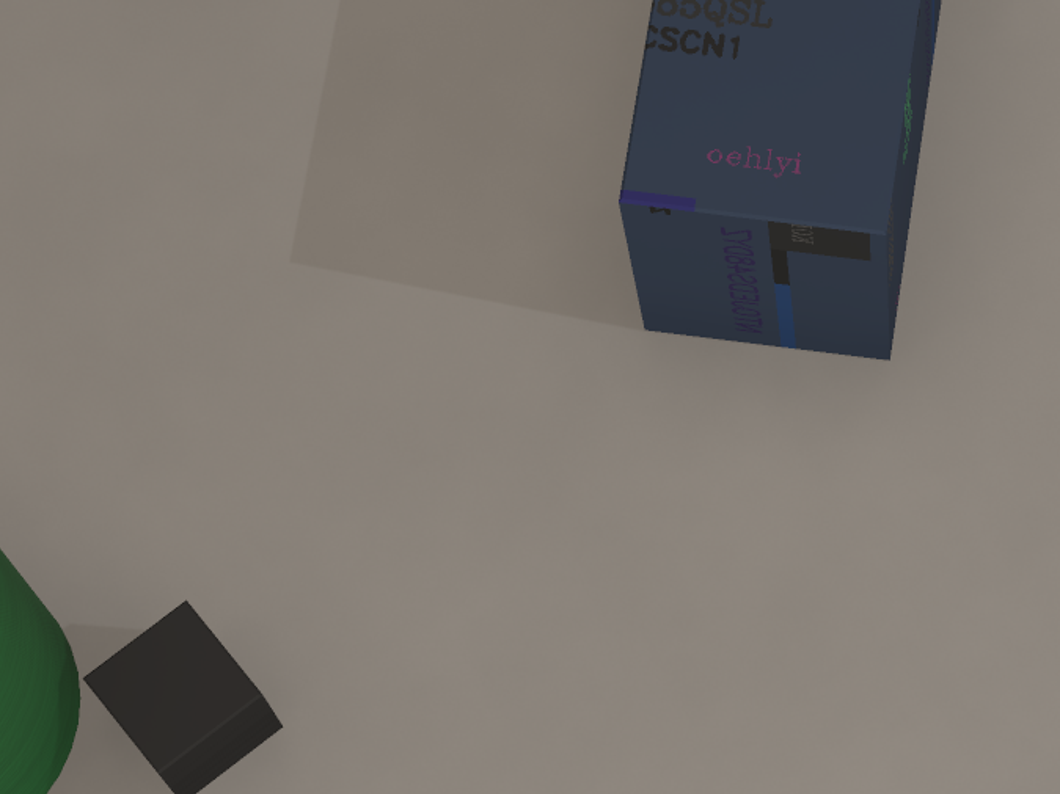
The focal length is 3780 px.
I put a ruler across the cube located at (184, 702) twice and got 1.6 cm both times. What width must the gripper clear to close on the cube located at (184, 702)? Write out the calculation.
True span = 1.6 cm (as stated)
No estimate is needed, so the answer is 1.6 cm.
